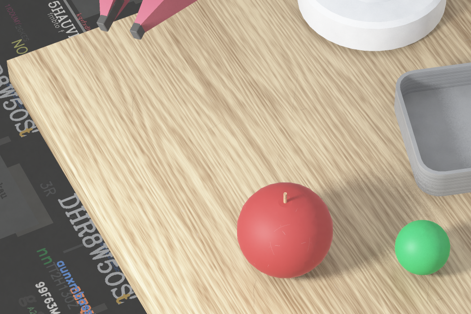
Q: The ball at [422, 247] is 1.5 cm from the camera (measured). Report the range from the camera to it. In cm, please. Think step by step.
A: 1.5 cm can't be right, so I'll go by the picture.
Physical size ~ 4.2 cm
Edge pixels: (401, 264), (443, 230)
Size in the image = sqrt((443 - 401)**2 + (264 - 230)**2) = 54 px
Focal length ~ 1910 px
Depth = focal length * physical size / size in the image = 1910 * 4.2 / 54 = 148.6 cm
